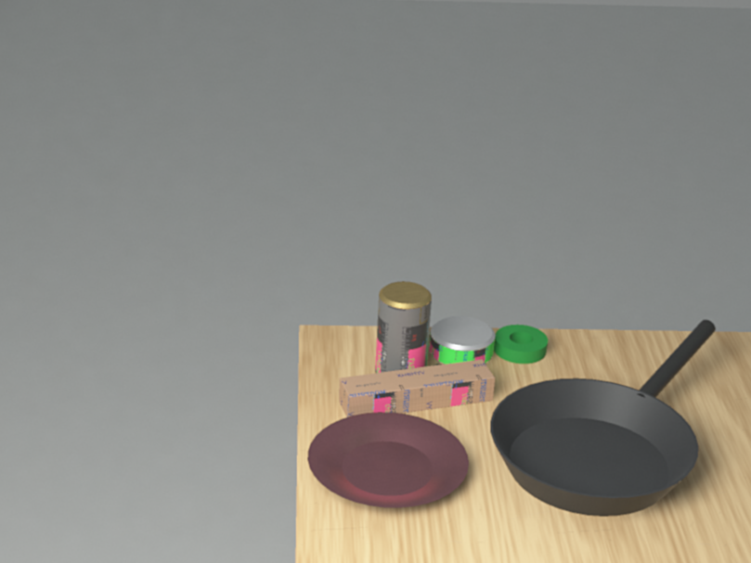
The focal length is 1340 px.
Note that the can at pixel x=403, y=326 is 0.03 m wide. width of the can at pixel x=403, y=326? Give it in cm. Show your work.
Actual size ≈ 3.0 cm, as given
There's nothing to calculate: the width is 3.0 cm.
